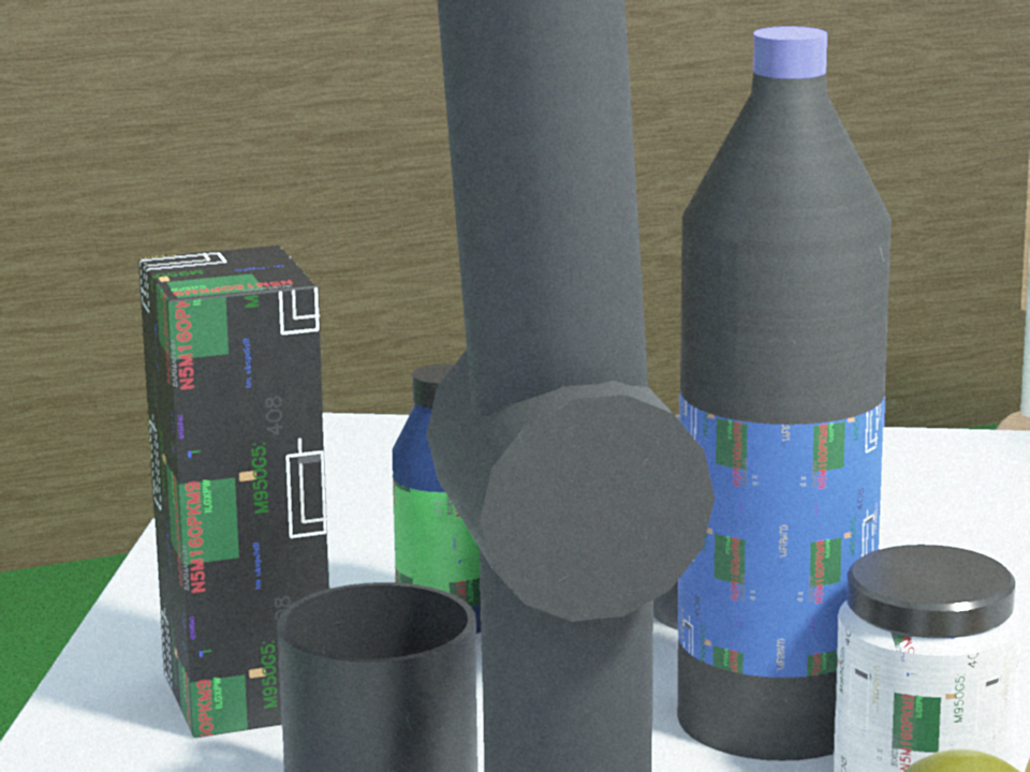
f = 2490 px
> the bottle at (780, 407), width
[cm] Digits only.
8.6
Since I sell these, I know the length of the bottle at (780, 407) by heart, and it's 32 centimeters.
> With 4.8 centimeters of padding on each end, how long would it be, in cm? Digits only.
41.6
